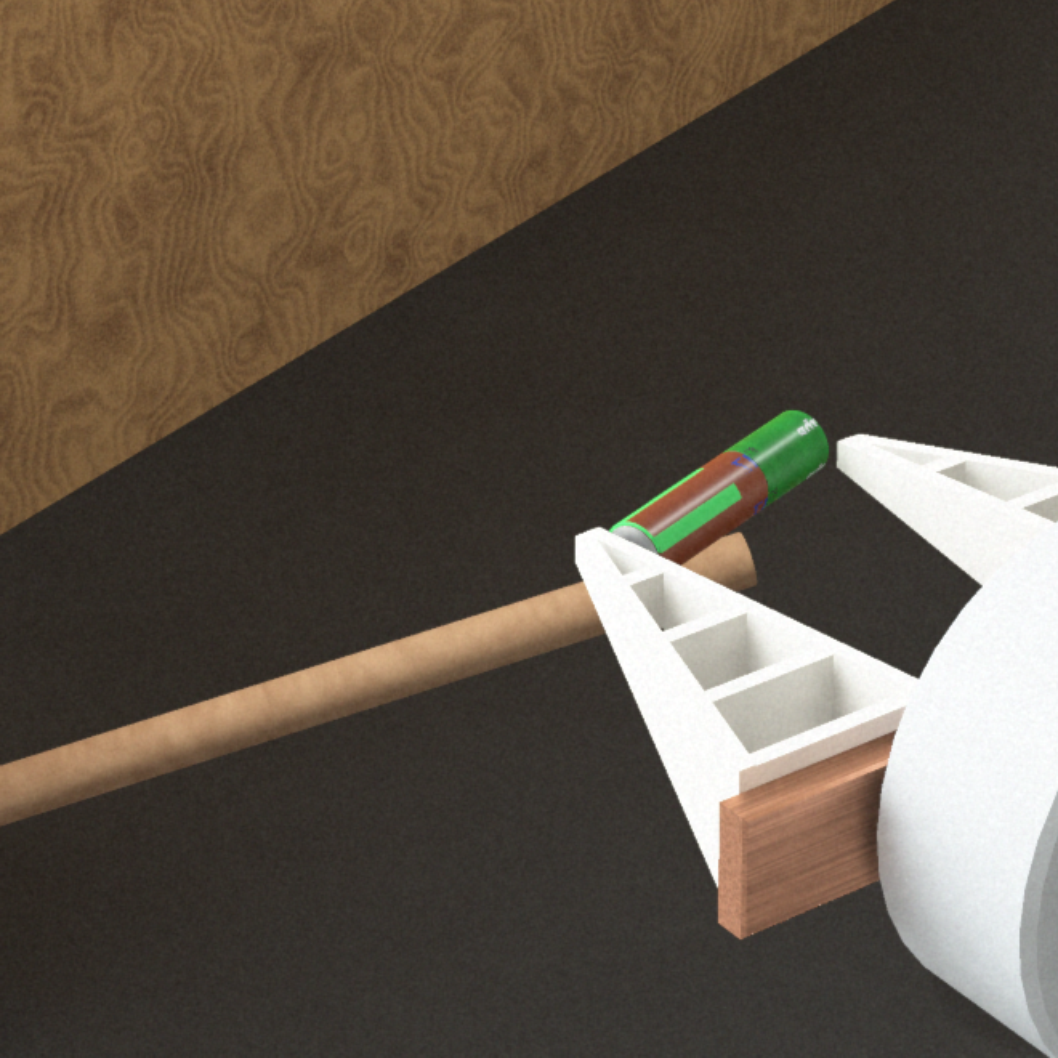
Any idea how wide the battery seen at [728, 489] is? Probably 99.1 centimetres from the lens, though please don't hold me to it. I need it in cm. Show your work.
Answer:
Distance from the camera ≈ 70.9 cm
Edges: (706, 465), (743, 521)
Span in pixels = sqrt((743 - 706)^2 + (521 - 465)^2) = 67 px
Focal length ≈ 4740 px
Actual span = distance from the camera * span in pixels / focal length = 70.9 * 67 / 4740 = 1.0 cm
